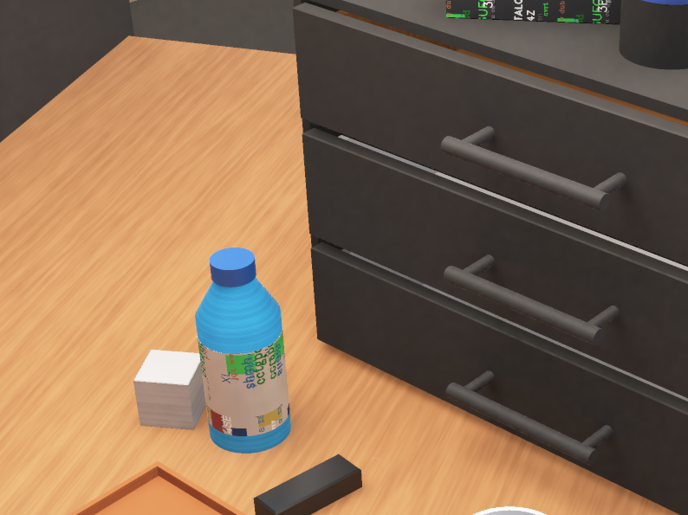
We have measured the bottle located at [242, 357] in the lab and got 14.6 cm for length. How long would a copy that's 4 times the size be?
58.4 cm
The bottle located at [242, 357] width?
5.7 cm
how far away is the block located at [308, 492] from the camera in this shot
104.4 cm
